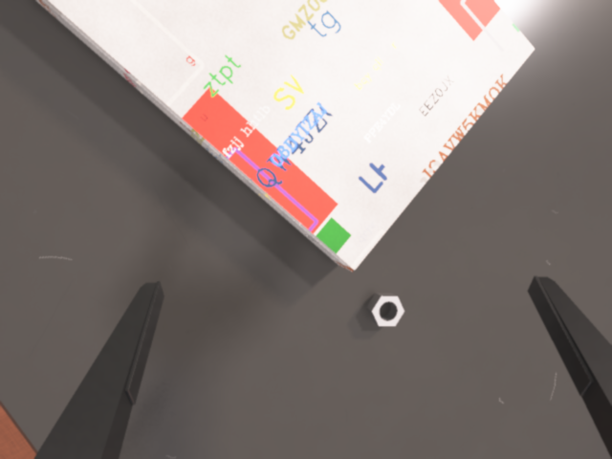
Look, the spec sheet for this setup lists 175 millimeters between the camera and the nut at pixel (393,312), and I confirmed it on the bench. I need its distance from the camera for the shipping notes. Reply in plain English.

It's 175 millimeters away.

